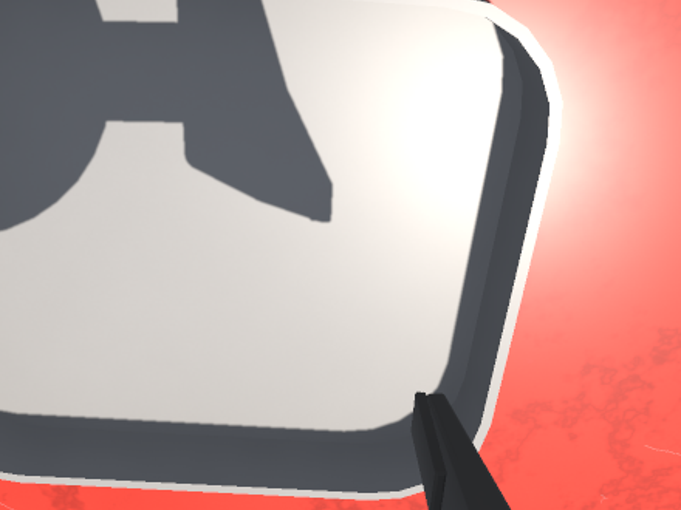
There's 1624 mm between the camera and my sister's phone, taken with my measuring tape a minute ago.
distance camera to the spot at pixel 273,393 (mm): 178
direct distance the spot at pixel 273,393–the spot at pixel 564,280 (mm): 76
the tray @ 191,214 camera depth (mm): 153
